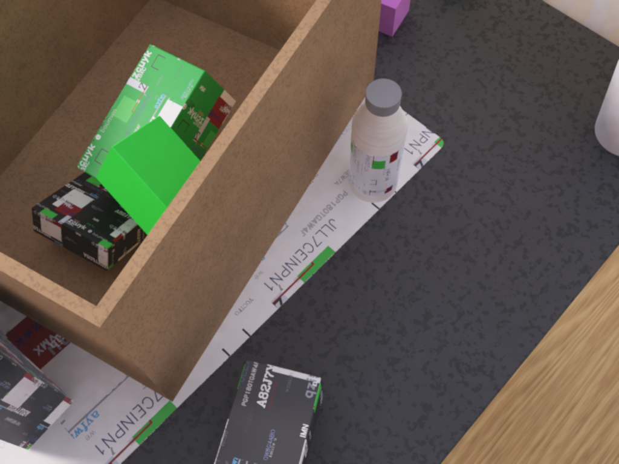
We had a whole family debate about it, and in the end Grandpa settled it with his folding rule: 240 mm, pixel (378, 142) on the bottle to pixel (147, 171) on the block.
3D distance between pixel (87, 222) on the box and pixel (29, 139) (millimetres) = 196
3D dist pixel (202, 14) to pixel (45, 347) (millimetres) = 494
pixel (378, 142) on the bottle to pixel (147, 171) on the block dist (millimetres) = 240
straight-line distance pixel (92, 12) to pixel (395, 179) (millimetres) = 443
